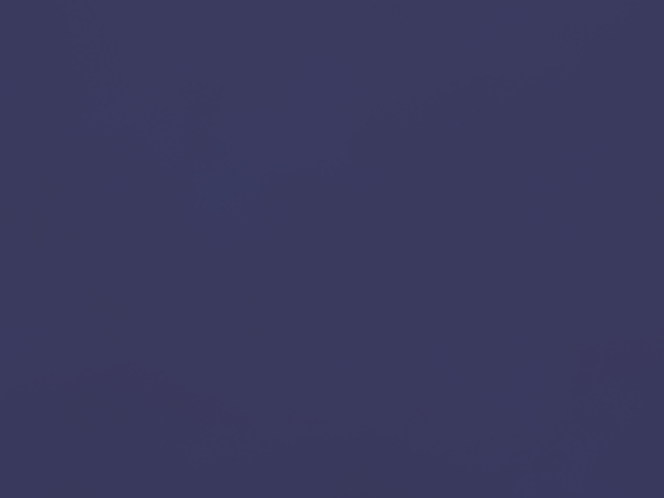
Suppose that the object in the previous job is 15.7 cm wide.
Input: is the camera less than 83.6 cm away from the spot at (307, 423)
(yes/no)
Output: yes
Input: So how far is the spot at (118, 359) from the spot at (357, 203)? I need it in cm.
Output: around 8.2 cm
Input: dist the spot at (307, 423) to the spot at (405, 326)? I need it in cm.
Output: around 4.1 cm
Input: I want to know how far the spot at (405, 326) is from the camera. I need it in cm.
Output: around 52.5 cm
